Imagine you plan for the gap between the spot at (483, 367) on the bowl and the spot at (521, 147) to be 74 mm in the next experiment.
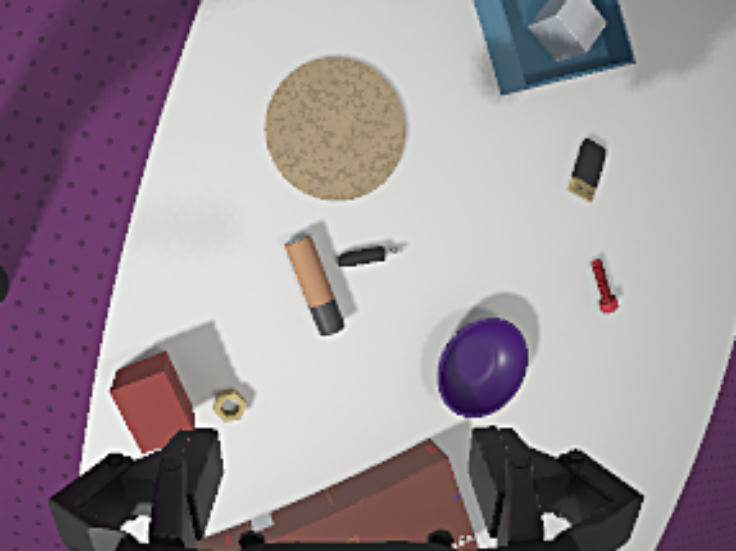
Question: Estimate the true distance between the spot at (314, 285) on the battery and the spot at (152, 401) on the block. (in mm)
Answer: 122

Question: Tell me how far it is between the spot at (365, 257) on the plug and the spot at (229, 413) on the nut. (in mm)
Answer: 138

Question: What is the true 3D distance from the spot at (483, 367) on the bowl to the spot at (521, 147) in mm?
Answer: 171

